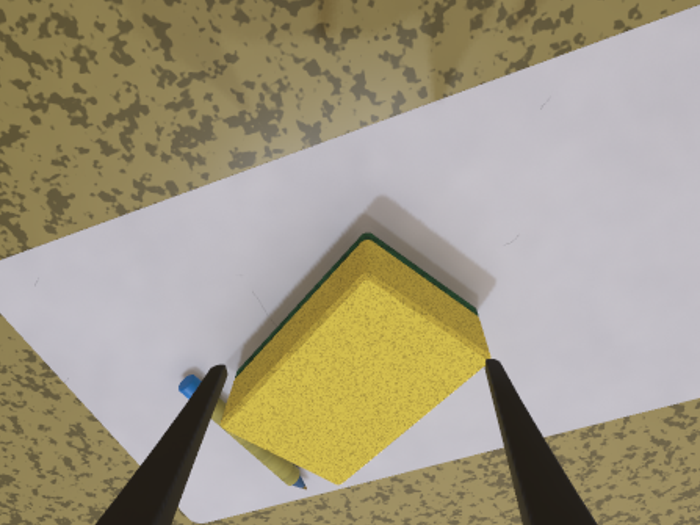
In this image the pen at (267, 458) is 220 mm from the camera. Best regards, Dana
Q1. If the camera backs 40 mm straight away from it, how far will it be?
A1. 260 mm

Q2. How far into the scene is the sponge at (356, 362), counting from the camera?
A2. around 165 mm

